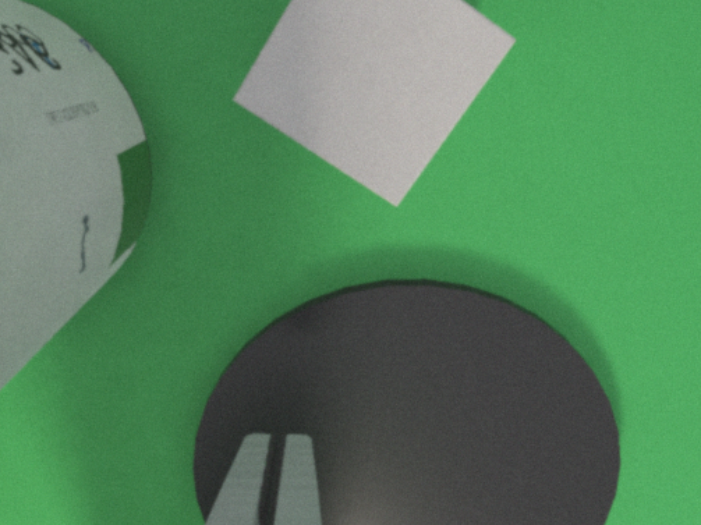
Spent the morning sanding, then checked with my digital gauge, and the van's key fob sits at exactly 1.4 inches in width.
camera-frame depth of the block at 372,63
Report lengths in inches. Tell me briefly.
About 3.6 inches from the camera.
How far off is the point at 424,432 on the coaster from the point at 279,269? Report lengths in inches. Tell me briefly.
Approximately 2 inches.
